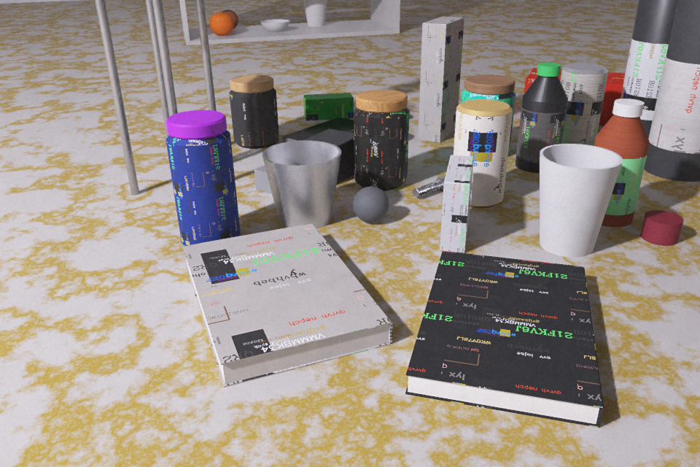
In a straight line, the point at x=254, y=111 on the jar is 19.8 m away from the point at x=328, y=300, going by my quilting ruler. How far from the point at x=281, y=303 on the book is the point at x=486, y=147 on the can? 13.1 inches.
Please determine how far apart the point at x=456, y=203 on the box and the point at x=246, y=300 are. 9.4 inches.
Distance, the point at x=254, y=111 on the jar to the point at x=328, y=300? I think there's been a mix-up: it looks like 19.8 inches, not 19.8 m.
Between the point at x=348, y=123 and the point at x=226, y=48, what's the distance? 36.8 inches.
